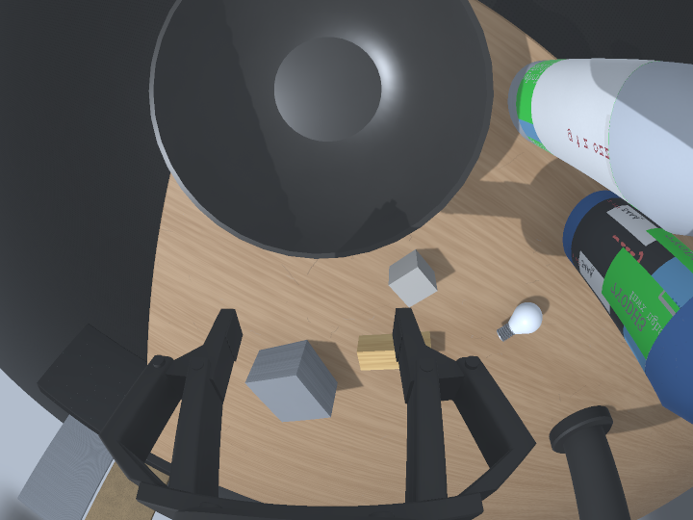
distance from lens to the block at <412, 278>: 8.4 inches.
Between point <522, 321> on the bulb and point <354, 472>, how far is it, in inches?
Approx. 14.3 inches
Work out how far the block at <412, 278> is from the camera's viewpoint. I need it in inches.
8.4 inches
